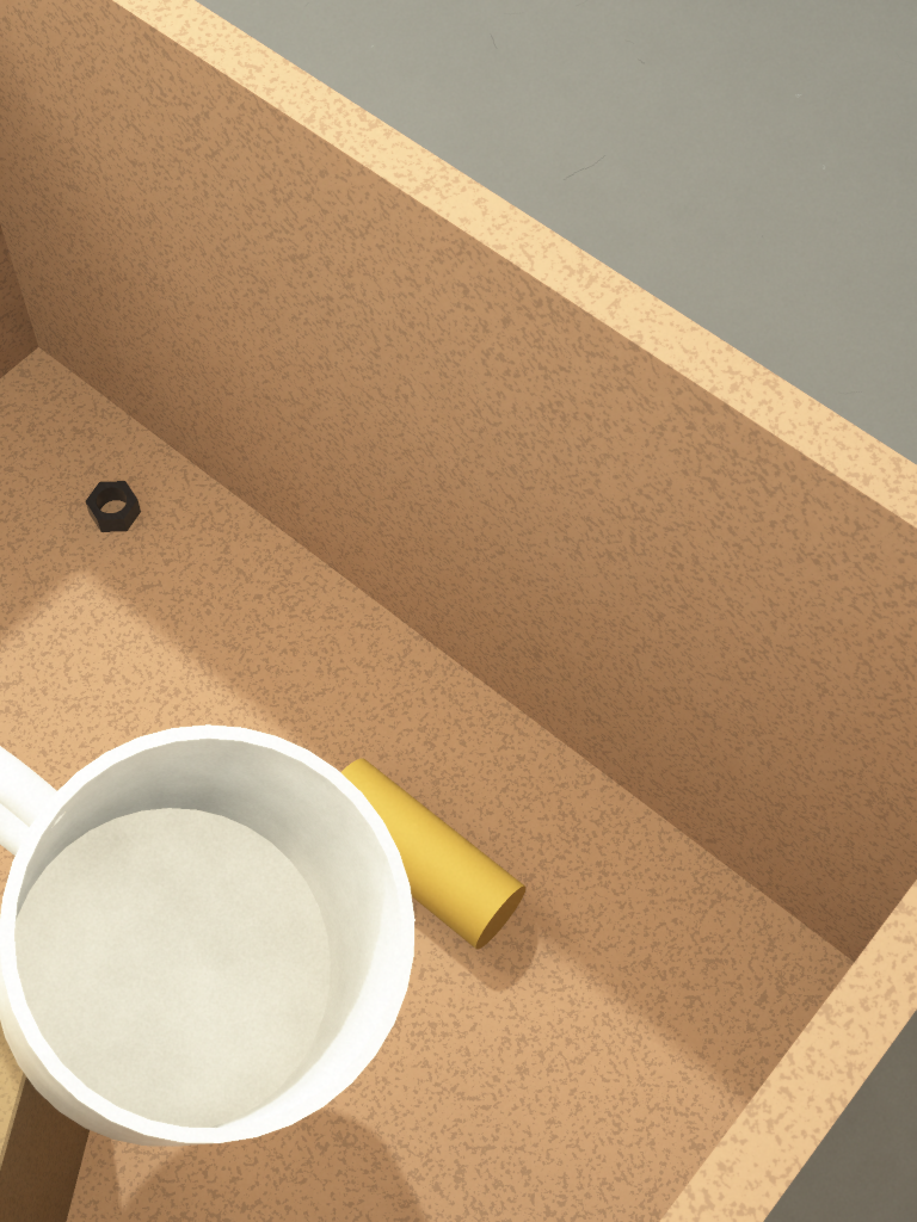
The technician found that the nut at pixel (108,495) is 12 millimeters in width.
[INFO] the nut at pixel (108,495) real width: 12 millimeters.
